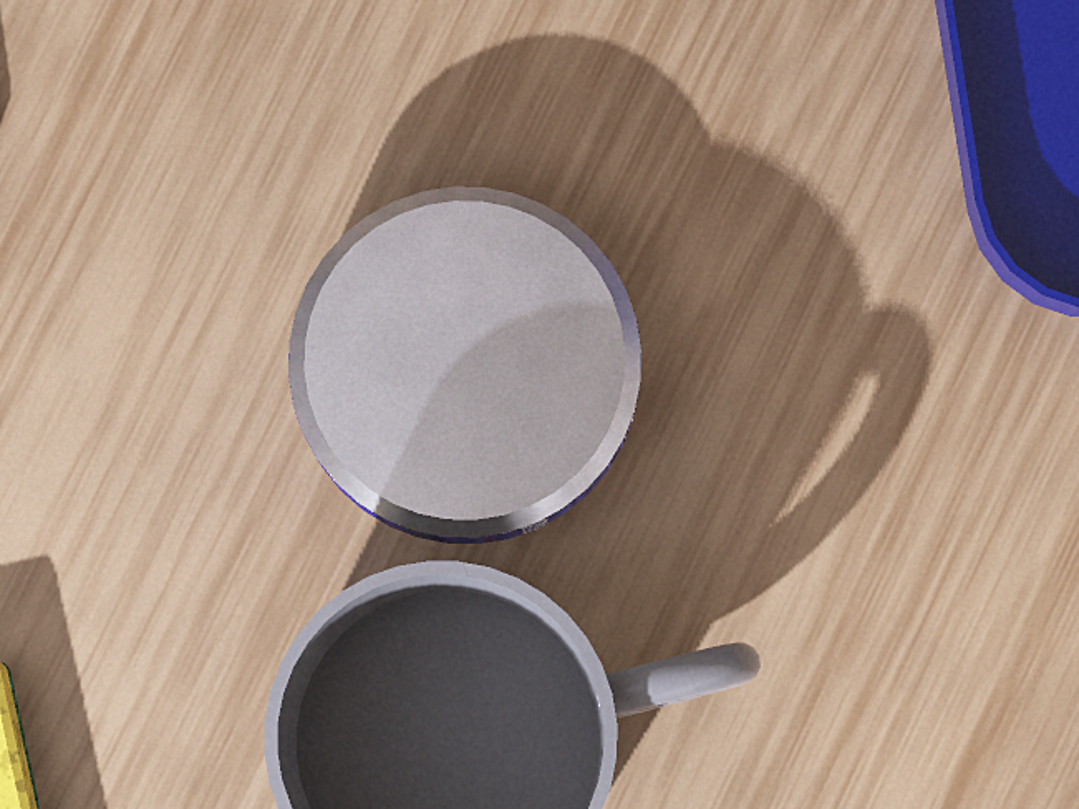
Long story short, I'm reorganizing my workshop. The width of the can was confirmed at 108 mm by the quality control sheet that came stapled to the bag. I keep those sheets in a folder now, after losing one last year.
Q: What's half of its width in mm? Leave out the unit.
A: 54
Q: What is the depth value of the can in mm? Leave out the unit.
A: 1365
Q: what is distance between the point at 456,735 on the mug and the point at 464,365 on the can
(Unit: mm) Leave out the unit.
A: 119
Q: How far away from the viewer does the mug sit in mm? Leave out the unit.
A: 1392
